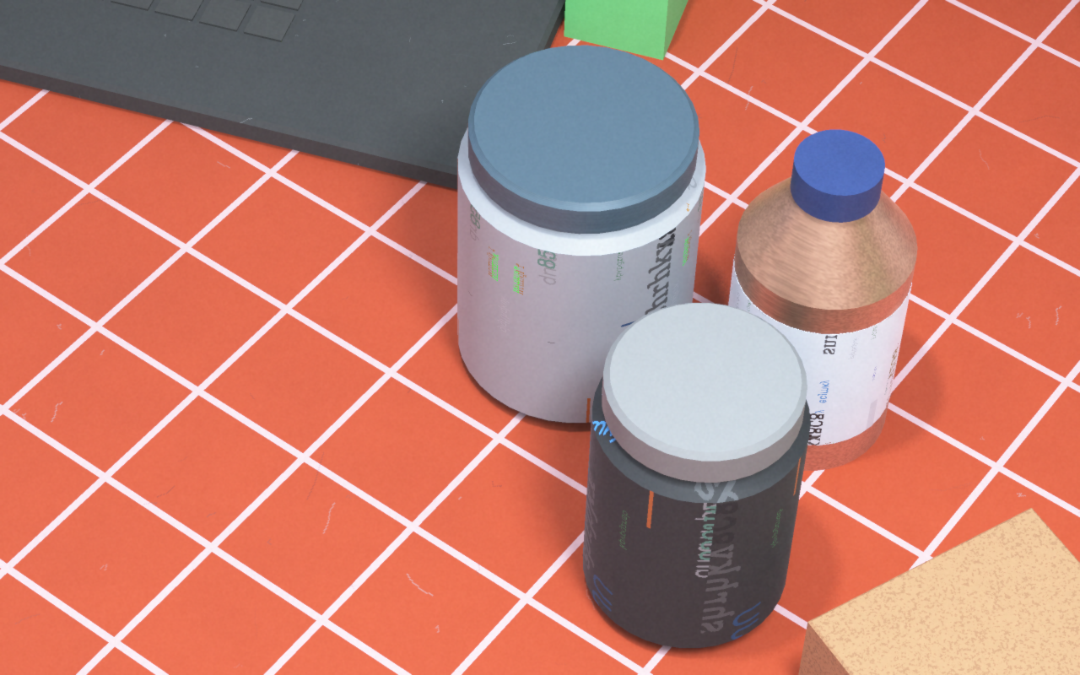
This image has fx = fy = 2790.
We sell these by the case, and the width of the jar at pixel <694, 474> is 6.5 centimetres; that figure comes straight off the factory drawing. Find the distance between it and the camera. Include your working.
True span: about 6.5 cm (as stated)
Opposite edges: (589, 460), (800, 490)
Apparent span = sqrt((800 - 589)^2 + (490 - 460)^2) = 213 px
Depth = focal length * true span / apparent span = 2790 * 6.5 / 213 = 85.1 cm
